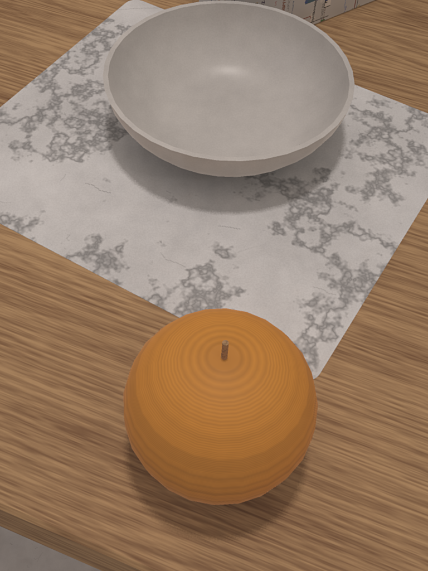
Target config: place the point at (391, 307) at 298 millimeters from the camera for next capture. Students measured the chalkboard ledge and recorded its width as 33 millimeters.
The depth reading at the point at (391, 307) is 423 millimeters.
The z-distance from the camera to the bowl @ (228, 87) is 521 millimeters.
